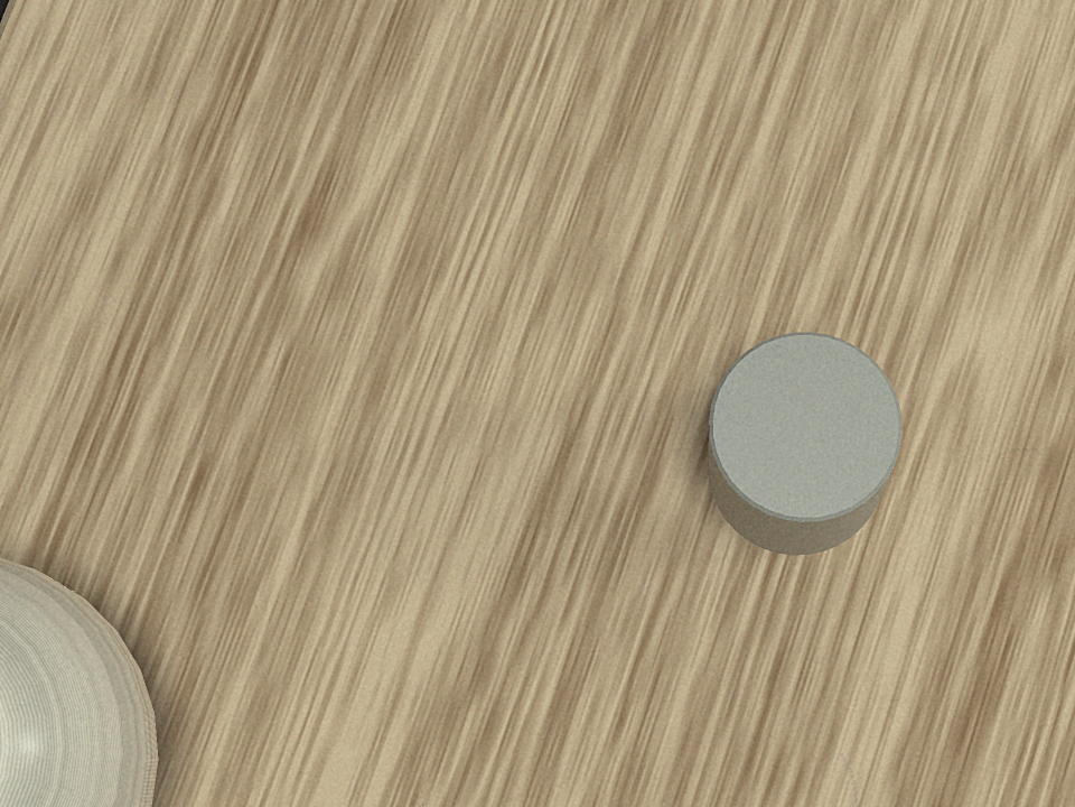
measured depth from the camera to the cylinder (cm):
40
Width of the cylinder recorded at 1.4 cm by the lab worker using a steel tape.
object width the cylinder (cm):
1.4
